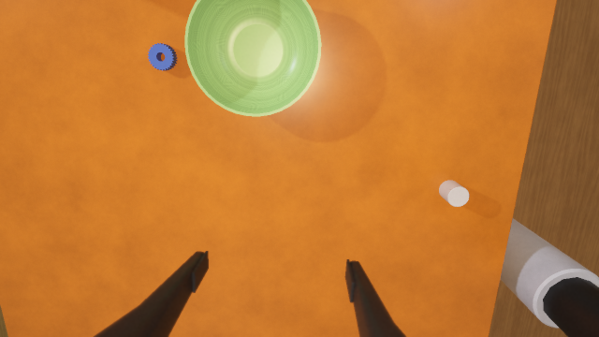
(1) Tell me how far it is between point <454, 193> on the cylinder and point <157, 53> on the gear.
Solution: Looks like 37.1 cm.
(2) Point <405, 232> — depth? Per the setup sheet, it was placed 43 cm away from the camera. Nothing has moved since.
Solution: It's 43 cm away.
